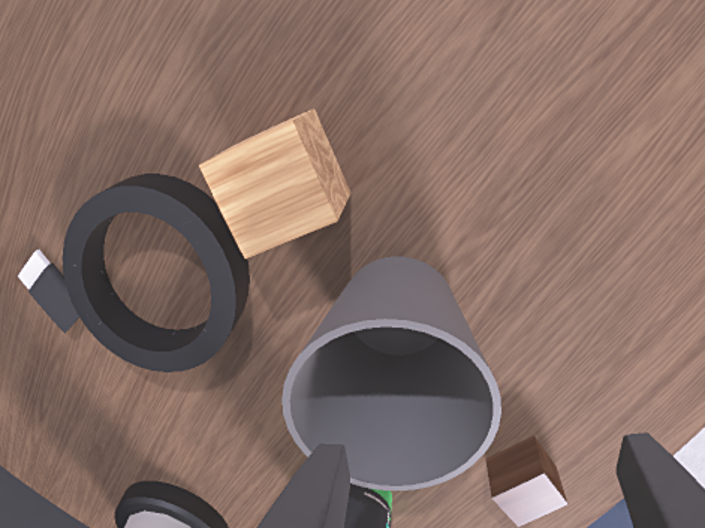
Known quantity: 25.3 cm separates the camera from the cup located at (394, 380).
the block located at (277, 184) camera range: 20.2 cm
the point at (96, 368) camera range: 30.3 cm
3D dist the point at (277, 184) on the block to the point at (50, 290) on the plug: 16.8 cm
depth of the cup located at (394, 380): 25.3 cm
